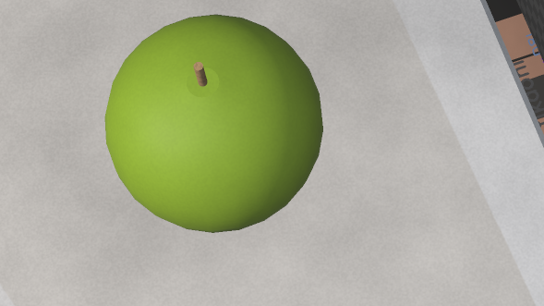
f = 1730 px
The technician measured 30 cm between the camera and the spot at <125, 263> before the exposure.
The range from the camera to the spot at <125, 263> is 30 cm.
